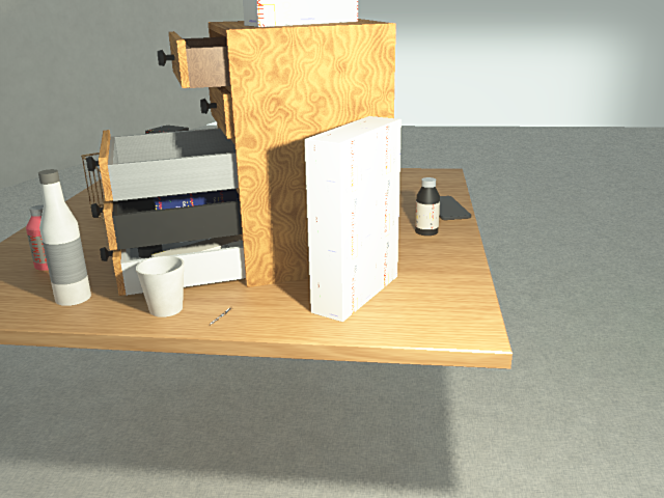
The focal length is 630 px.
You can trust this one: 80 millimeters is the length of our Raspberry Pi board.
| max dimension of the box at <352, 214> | 309 millimeters |
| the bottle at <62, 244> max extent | 234 millimeters |
